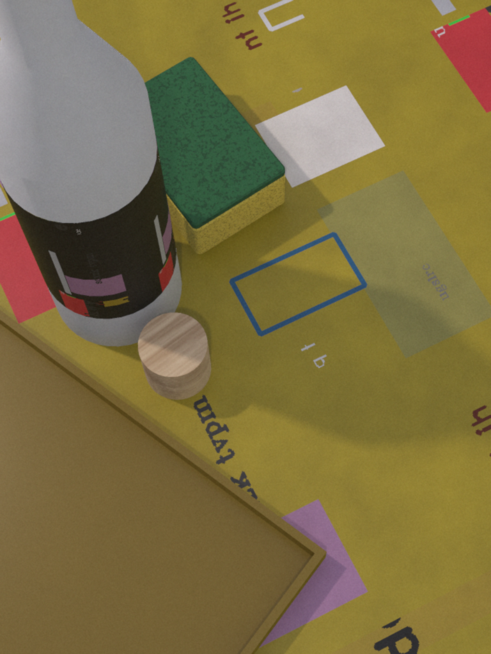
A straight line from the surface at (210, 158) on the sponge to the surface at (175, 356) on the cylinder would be 12.5 cm long.
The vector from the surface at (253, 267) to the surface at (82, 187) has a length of 20 cm.
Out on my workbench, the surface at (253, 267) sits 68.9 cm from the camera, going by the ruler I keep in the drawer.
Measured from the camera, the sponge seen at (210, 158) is 67.4 cm away.
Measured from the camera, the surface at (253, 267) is 68.9 cm away.
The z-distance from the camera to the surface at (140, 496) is 63.1 cm.
